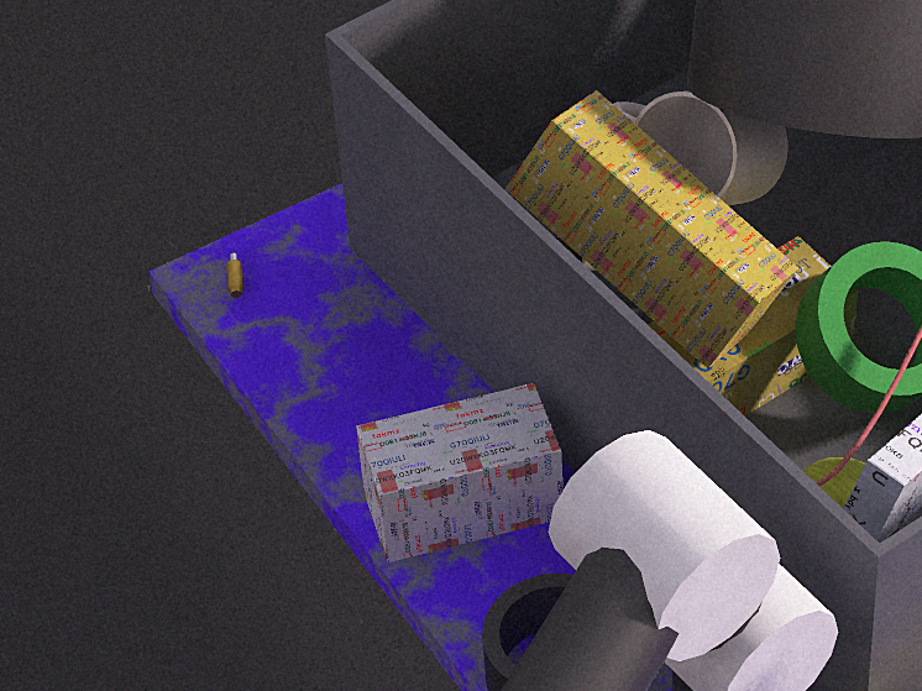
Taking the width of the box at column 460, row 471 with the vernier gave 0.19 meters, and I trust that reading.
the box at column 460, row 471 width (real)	0.19 meters
